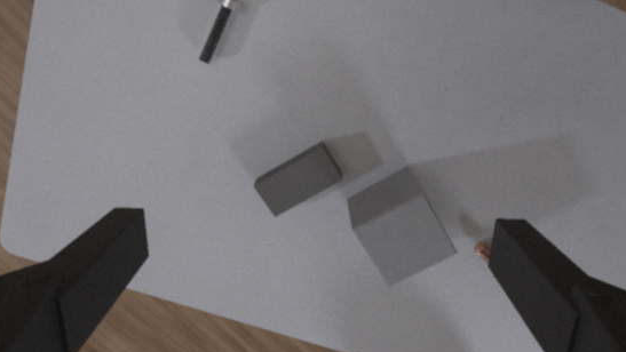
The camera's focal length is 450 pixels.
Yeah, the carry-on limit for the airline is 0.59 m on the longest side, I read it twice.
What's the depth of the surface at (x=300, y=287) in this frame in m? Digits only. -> 0.273
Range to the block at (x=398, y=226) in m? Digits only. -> 0.215
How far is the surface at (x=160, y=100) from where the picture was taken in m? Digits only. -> 0.232
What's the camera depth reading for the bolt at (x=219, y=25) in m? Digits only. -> 0.211
